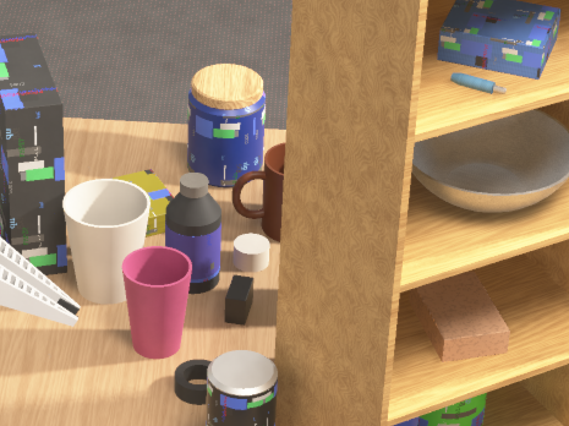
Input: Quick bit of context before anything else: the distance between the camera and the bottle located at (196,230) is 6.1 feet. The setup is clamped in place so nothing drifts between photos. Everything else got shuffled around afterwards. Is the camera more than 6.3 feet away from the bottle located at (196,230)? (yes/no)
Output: no
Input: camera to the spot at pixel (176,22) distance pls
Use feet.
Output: around 12.4 feet
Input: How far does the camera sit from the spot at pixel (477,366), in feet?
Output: around 5.3 feet
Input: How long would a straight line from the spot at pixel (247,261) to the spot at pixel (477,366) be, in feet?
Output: around 1.3 feet
